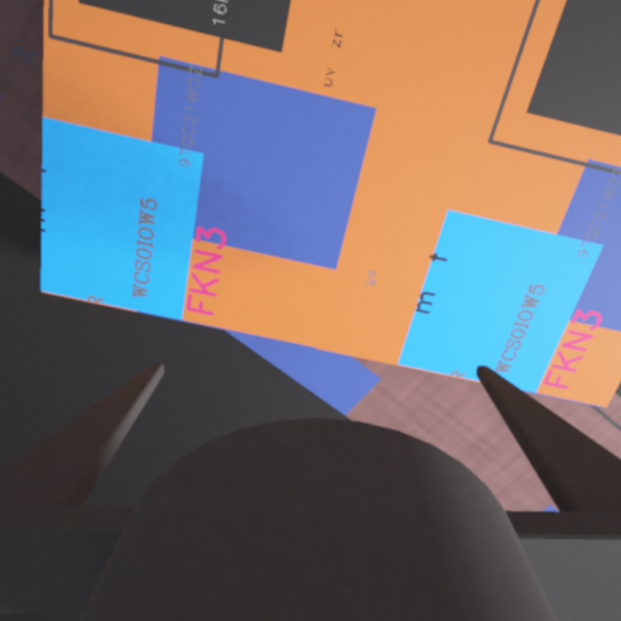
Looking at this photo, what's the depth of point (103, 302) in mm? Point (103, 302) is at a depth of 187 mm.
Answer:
187 mm.
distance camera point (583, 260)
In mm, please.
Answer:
About 178 mm.
